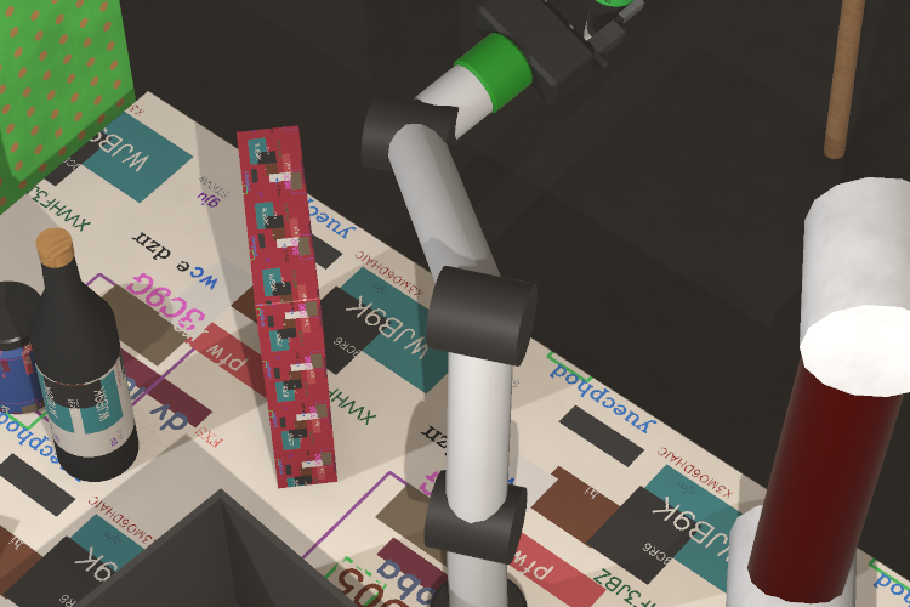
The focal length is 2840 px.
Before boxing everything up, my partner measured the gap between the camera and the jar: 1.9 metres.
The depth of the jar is 1.9 metres.
